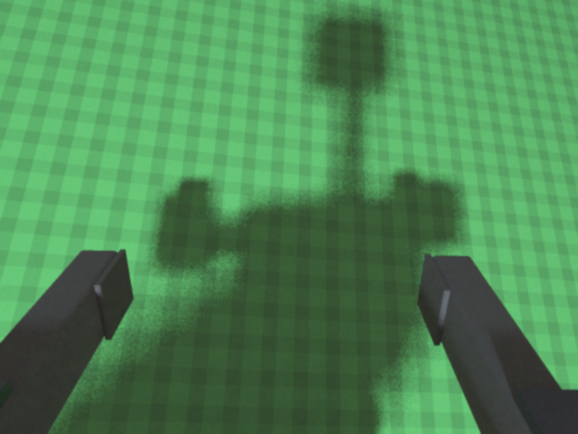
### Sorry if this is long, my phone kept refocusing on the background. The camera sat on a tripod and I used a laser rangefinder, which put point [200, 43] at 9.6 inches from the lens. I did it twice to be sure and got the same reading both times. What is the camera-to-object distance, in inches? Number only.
9.6

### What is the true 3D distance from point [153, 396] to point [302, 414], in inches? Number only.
2.4

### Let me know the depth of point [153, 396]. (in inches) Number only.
7.1

